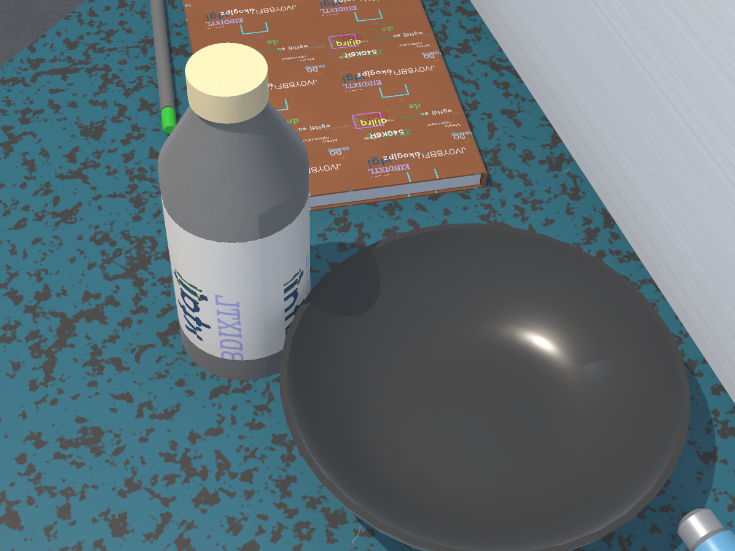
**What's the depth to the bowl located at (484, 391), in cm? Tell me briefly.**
The depth of the bowl located at (484, 391) is 54.7 cm.

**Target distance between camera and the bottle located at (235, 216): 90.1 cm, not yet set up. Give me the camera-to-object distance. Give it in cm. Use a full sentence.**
Seen from the camera, the bottle located at (235, 216) lies at a depth of 47.1 cm.

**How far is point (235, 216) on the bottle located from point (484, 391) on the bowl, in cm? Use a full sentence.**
The Euclidean distance from point (235, 216) on the bottle to point (484, 391) on the bowl measures 14.7 cm.

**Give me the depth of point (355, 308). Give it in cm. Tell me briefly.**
The distance from the camera to point (355, 308) is 55 cm.

